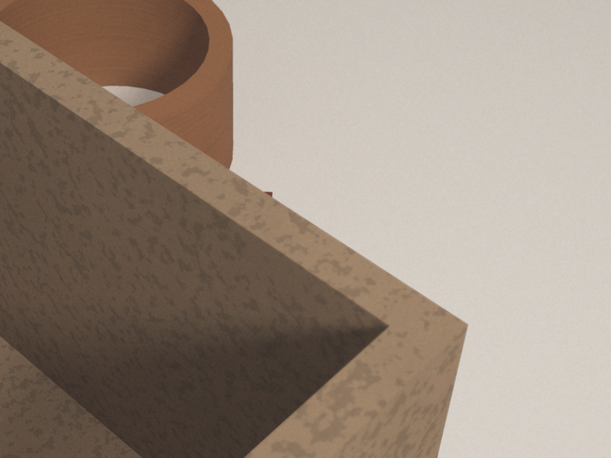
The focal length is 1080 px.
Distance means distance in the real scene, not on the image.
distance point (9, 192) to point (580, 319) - 7.3 inches.
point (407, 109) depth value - 16.6 inches.
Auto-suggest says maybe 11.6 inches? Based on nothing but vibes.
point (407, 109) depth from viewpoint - 16.6 inches.
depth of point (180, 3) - 15.1 inches.
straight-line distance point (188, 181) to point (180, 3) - 7.5 inches.
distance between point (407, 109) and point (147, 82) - 4 inches.
